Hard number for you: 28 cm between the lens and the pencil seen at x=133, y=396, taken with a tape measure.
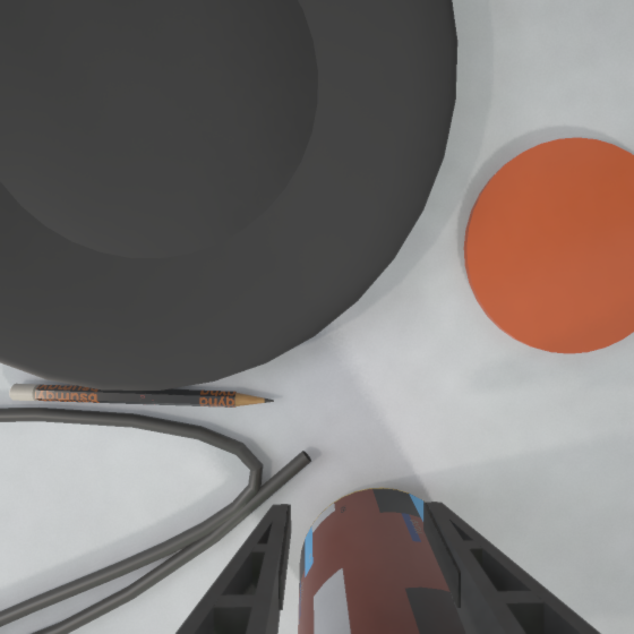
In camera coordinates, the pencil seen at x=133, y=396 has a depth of 28 cm.
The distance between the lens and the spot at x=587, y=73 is 28 cm.
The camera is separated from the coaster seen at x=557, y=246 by 28 cm.
